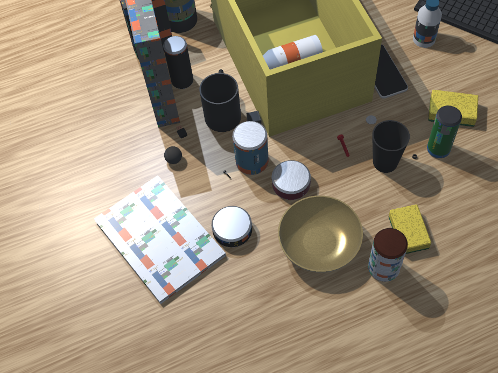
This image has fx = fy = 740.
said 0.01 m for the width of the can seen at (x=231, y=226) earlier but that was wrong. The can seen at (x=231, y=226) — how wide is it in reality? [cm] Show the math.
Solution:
Depth ≈ 154.1 cm
Edges: (211, 226), (252, 226)
Size in pixels = 252 − 211 = 41 px
True size = depth × size in pixels ÷ focal length = 154.1 × 41 ÷ 740 = 8.5 cm
